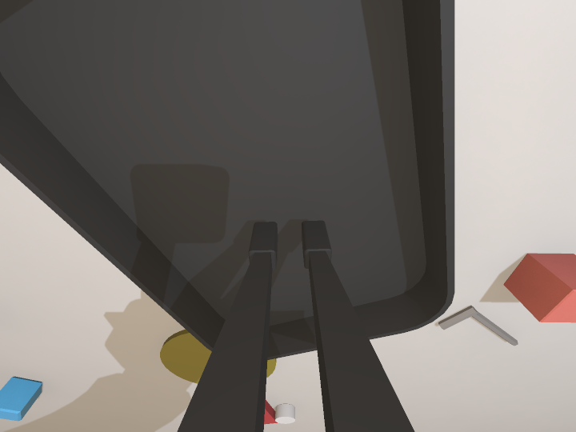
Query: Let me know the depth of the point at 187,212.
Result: It's 12 cm away.
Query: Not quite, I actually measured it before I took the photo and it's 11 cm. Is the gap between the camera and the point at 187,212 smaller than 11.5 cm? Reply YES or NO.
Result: YES.
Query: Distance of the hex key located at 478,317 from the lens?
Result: It's 15.3 cm away.
